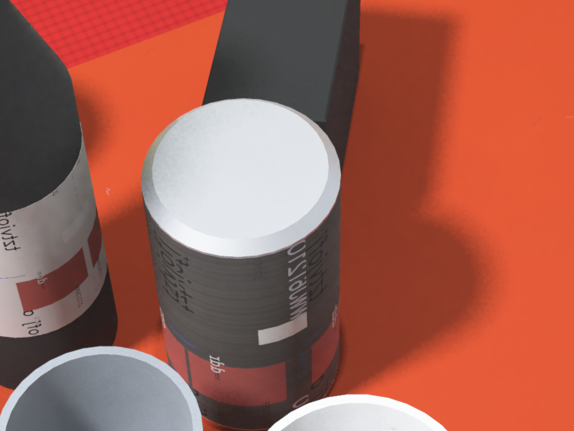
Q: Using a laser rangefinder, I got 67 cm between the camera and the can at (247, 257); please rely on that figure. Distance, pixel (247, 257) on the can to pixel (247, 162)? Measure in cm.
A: 4.6
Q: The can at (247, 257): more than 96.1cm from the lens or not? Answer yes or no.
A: No
